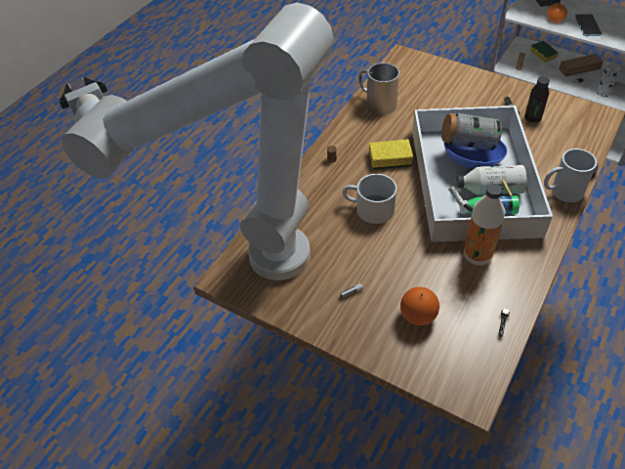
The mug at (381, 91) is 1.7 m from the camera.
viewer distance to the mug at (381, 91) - 1.7 m.
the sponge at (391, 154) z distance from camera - 1.61 m.
